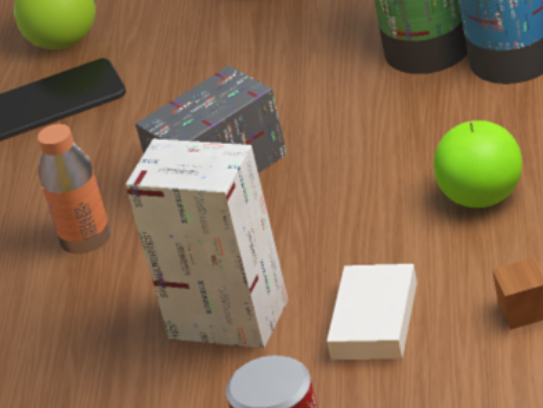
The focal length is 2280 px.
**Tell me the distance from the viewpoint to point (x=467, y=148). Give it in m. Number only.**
2.02

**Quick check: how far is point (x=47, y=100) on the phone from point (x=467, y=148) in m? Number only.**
0.5

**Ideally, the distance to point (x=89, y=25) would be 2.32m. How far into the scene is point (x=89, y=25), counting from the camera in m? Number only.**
2.38

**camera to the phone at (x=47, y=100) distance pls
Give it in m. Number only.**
2.32

